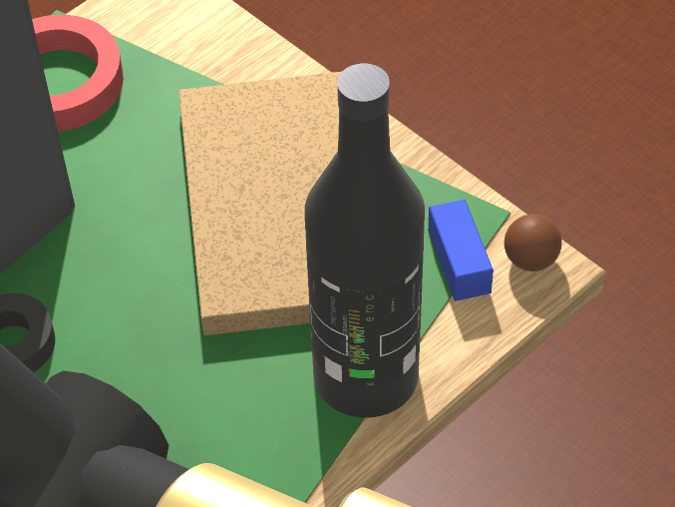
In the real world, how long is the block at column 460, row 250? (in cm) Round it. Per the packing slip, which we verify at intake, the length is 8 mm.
It looks closer to 8 centimeters, so I'd double-check that 8 mm.

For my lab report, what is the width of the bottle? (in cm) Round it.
7 centimeters.

